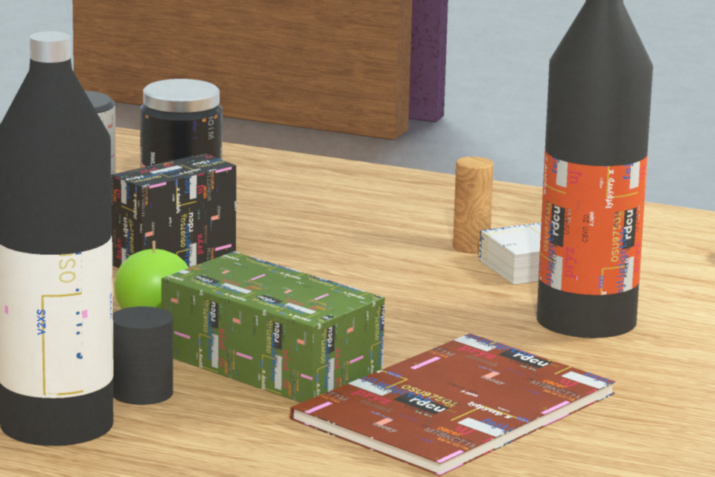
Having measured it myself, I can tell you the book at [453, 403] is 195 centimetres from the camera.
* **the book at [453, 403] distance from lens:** 195 centimetres
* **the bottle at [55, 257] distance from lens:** 183 centimetres
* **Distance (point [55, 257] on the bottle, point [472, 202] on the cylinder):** 57 centimetres
